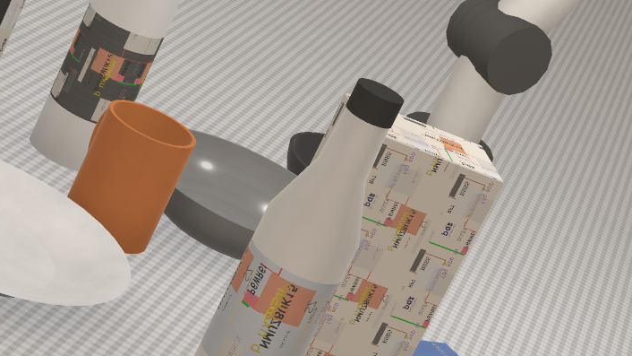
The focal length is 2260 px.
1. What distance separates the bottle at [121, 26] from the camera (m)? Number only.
1.63
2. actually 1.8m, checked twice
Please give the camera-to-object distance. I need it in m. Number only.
1.8
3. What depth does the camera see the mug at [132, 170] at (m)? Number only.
1.7
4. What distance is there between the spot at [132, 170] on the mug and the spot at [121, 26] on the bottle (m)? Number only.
0.15
